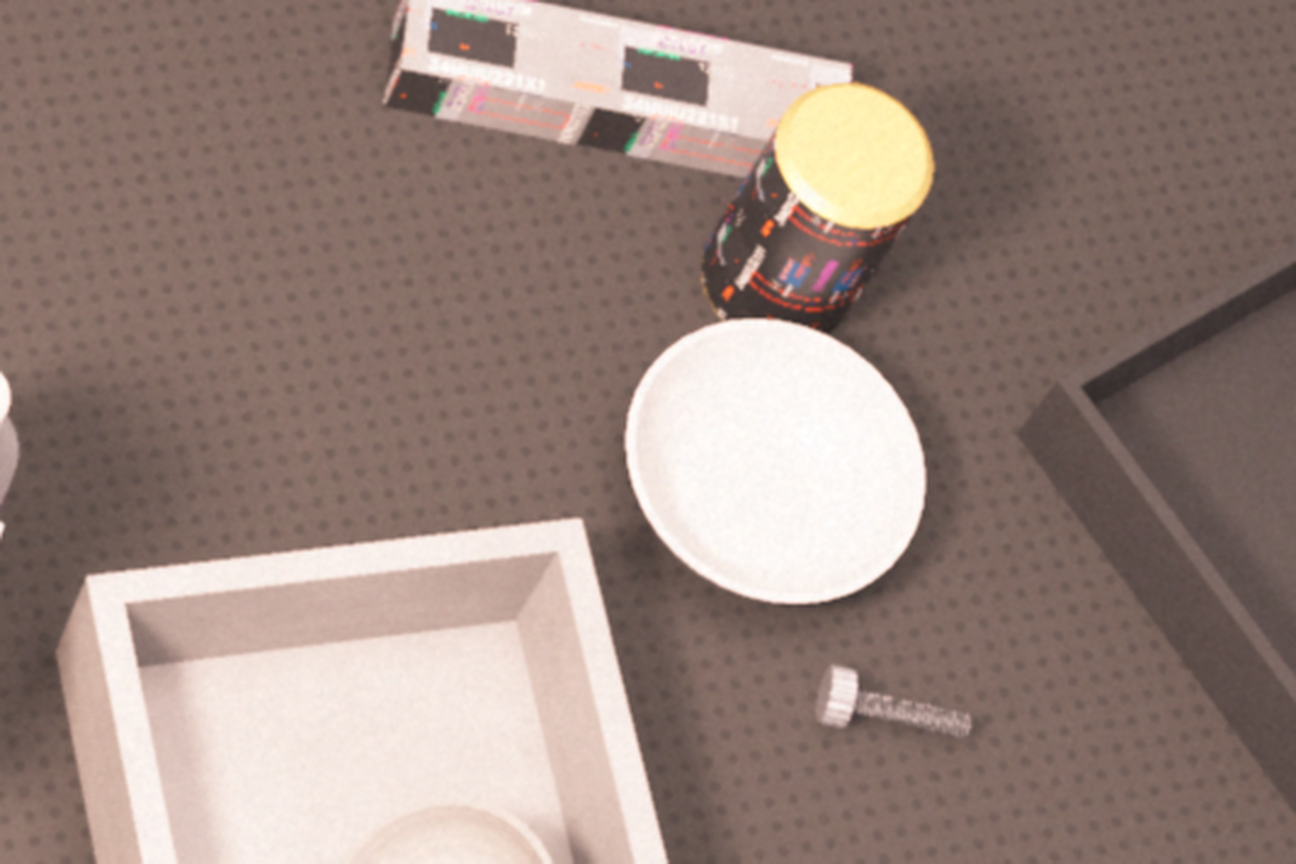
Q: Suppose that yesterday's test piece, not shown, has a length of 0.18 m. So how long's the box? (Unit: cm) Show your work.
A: Depth ≈ 209.5 cm
Opposite edges: (392, 40), (780, 118)
Apparent size = √((780 − 392)² + (118 − 40)²) = 396 px
Focal length ≈ 4950 px
Physical size = depth × apparent size ÷ focal length = 209.5 × 396 ÷ 4950 = 16.8 cm
